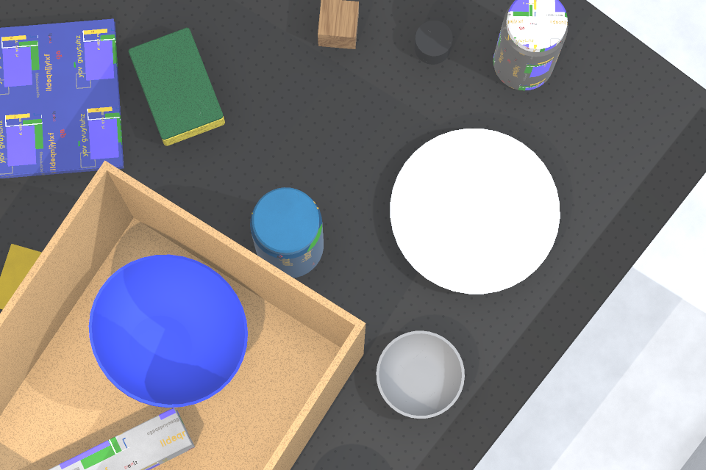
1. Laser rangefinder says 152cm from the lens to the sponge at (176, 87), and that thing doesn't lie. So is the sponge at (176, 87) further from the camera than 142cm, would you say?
yes
